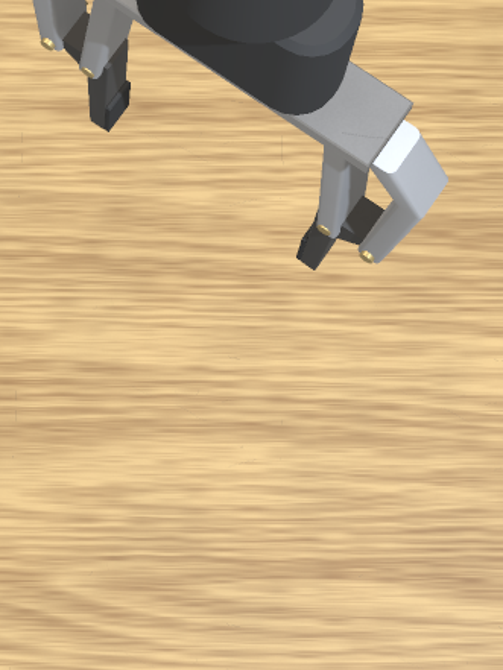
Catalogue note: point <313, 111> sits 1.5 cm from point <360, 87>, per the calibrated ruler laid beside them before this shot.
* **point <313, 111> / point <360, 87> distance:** 1.5 cm
